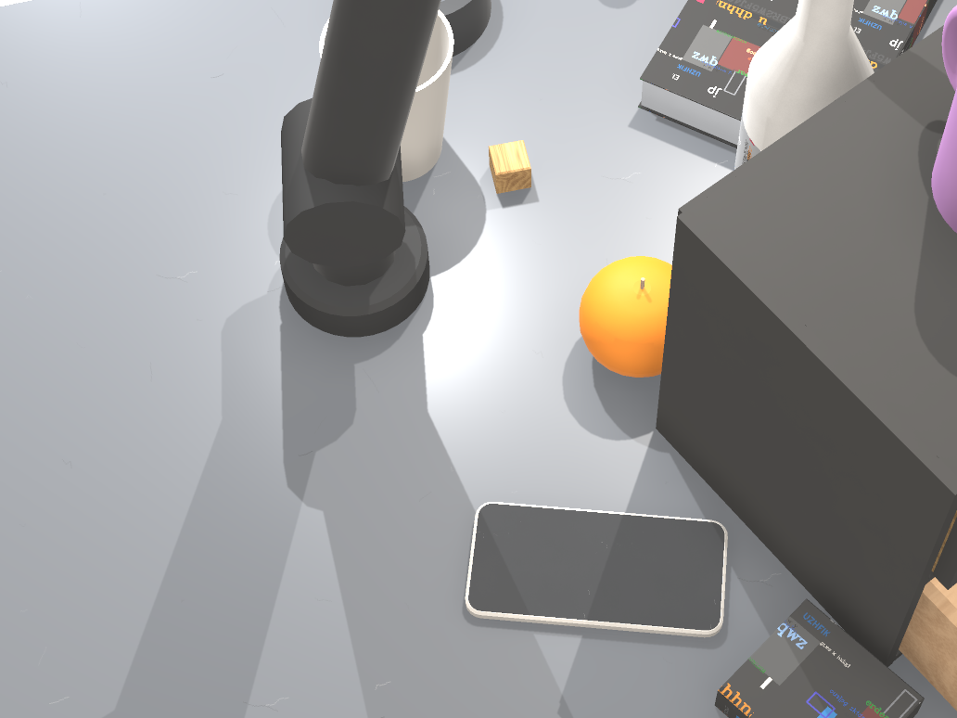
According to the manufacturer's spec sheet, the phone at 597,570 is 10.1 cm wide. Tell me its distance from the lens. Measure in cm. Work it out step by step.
Real span ≈ 10.1 cm (given)
Endpoints: (592, 627), (602, 511)
Apparent span = sqrt((602 - 592)^2 + (627 - 511)^2) = 116 px
Focal length ≈ 2010 px
Depth = focal length * real span / apparent span = 2010 * 10.1 / 116 = 175.0 cm
